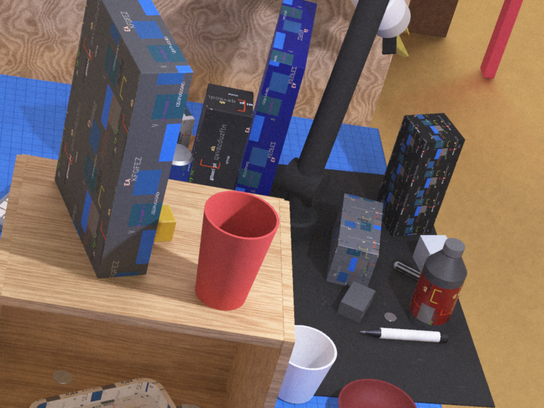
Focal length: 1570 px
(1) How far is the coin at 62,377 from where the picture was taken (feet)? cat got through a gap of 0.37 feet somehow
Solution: 7
